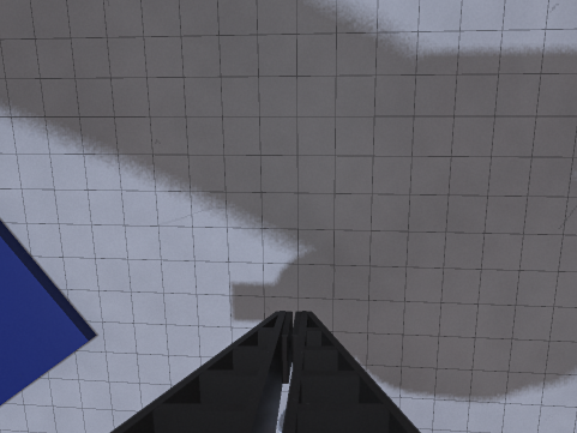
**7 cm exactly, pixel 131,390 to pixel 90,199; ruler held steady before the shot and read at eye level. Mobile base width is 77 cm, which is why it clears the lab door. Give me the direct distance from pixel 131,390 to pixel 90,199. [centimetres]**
7 cm

